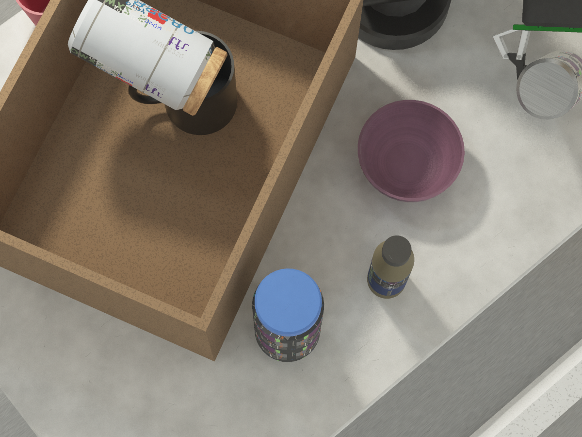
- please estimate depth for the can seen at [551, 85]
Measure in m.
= 1.32
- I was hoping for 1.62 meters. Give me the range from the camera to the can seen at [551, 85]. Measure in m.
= 1.32
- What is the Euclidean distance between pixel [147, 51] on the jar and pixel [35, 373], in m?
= 0.38
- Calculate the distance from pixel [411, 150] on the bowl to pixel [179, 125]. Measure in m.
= 0.27
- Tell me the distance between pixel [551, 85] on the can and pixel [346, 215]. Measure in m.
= 0.27
